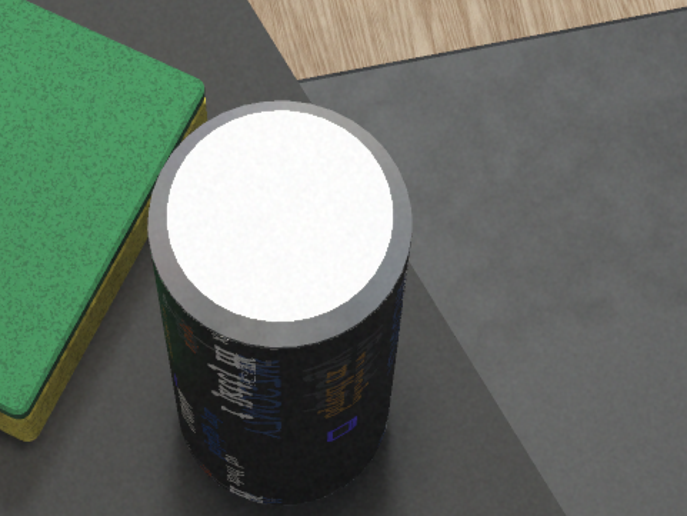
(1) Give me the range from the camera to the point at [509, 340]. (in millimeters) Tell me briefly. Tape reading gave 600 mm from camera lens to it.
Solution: The depth is 600 mm.
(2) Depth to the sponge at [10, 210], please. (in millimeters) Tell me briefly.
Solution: 581 mm.
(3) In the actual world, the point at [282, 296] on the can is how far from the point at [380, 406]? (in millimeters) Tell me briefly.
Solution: 91 mm
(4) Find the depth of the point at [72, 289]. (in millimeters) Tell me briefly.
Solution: Depth: 574 mm.
